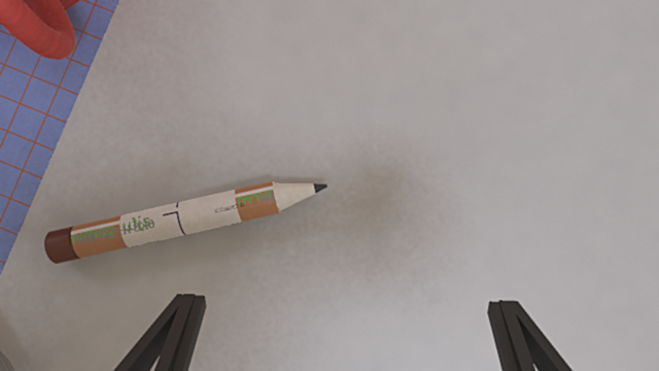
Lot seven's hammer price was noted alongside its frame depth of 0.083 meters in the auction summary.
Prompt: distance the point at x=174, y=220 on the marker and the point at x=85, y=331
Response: About 0.061 meters

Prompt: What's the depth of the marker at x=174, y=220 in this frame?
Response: About 0.252 meters

